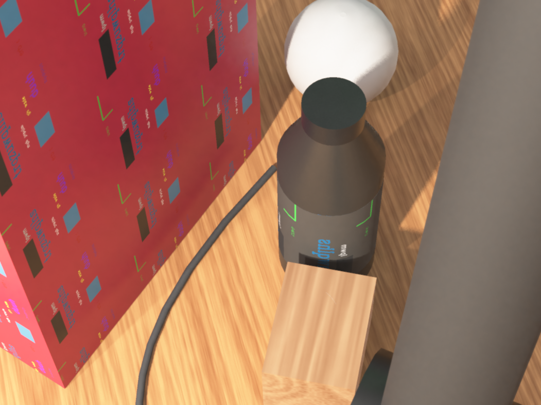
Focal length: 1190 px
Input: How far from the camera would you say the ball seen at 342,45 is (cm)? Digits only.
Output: 67
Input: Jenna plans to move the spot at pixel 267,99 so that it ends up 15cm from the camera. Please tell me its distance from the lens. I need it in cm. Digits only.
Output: 72
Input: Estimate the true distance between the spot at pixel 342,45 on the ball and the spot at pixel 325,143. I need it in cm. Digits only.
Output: 13
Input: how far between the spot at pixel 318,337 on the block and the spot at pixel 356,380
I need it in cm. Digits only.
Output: 3
